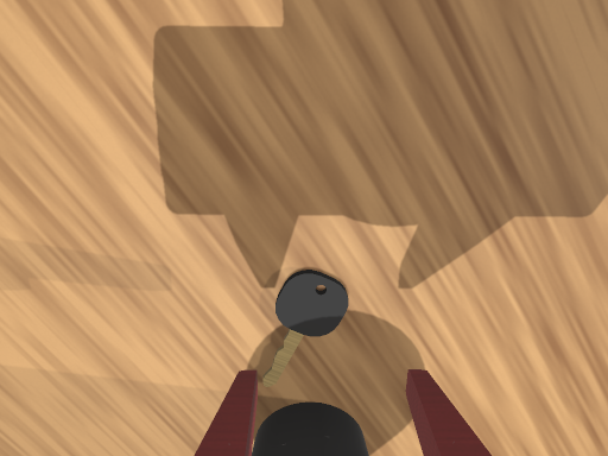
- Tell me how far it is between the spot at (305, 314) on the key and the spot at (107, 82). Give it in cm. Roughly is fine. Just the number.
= 10
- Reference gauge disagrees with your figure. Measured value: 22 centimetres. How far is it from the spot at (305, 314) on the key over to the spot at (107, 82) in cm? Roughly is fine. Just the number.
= 22
